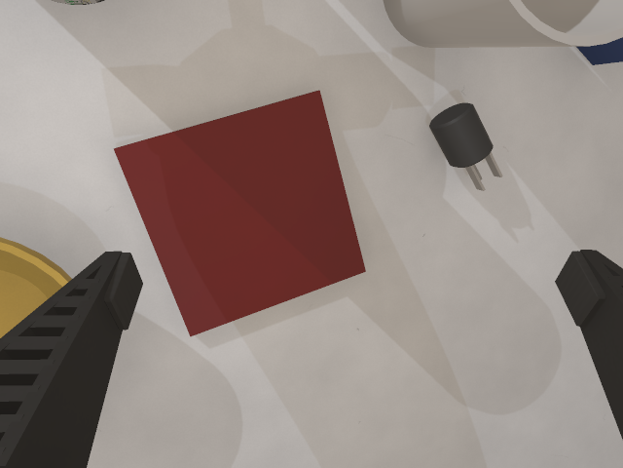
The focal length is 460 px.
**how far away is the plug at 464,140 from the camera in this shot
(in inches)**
9.4 inches

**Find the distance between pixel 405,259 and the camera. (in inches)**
10.9 inches

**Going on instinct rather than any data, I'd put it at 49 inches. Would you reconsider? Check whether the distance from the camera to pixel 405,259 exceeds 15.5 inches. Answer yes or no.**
No

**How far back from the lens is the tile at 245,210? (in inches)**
9.4 inches

